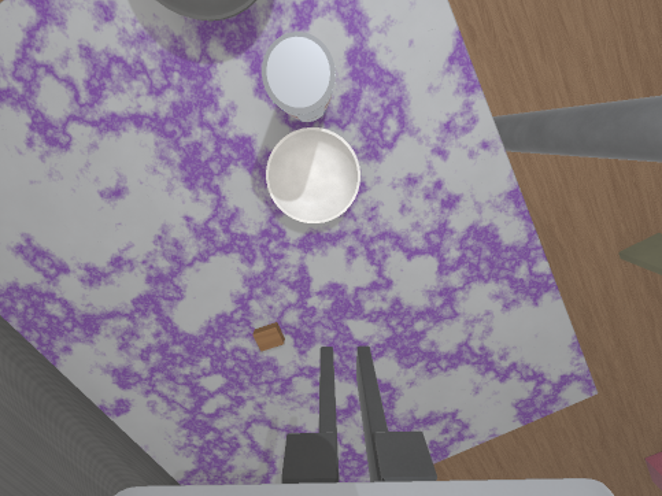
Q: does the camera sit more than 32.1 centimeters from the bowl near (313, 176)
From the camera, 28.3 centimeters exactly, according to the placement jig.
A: No
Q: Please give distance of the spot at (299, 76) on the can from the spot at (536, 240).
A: 26.8 centimeters
